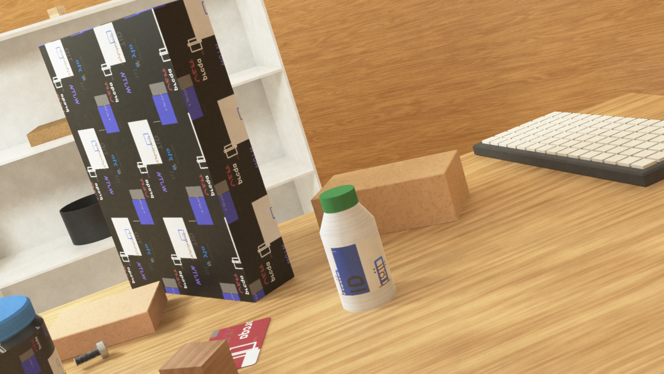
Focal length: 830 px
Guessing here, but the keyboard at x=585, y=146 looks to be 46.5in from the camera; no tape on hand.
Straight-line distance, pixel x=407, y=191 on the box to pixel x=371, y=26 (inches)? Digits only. 114.3
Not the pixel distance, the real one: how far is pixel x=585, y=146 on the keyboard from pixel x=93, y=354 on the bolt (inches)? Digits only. 21
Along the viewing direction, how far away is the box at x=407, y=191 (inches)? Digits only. 32.4
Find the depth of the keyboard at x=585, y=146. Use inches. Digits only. 34.4
